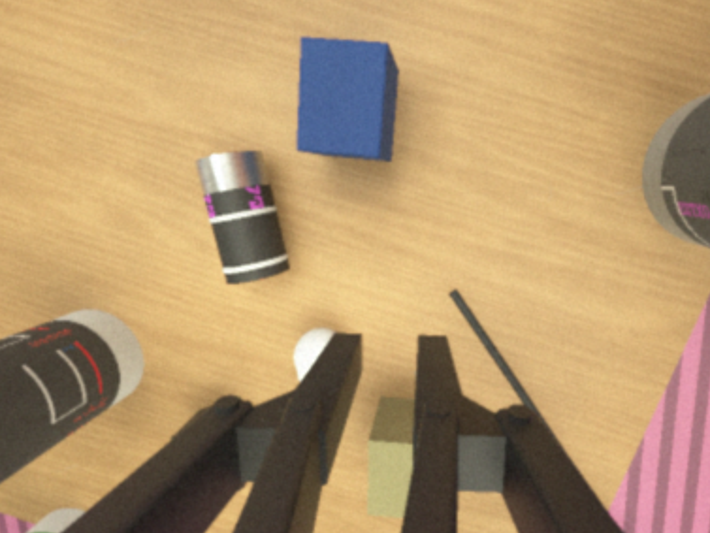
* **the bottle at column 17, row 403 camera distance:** 16 centimetres
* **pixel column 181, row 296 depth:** 20.5 centimetres
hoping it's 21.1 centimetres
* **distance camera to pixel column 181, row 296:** 20.5 centimetres
